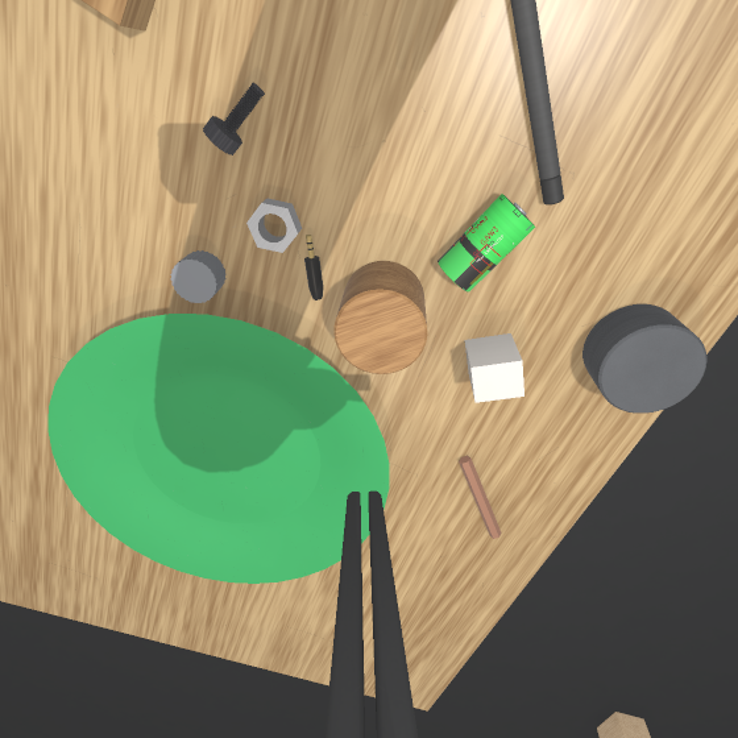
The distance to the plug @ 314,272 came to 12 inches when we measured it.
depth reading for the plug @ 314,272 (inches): 12
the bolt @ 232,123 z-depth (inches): 10.4
